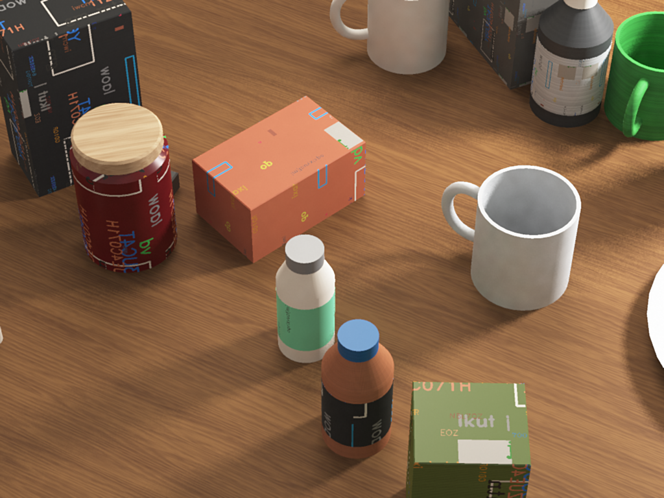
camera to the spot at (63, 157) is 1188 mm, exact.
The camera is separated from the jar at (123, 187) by 1080 mm.
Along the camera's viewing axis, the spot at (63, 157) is 1188 mm out.
